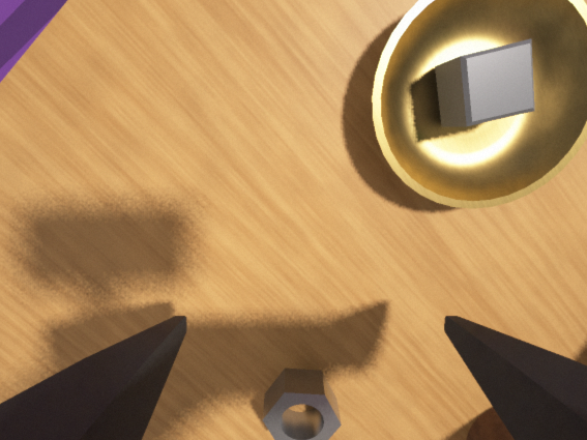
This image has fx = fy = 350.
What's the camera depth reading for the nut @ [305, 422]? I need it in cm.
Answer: Approximately 17.6 cm.
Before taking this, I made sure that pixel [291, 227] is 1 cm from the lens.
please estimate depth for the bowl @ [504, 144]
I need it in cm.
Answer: Approximately 14.5 cm.
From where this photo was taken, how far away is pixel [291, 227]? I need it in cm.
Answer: It looks closer to 15.7 cm, so I'd double-check that 1 cm.
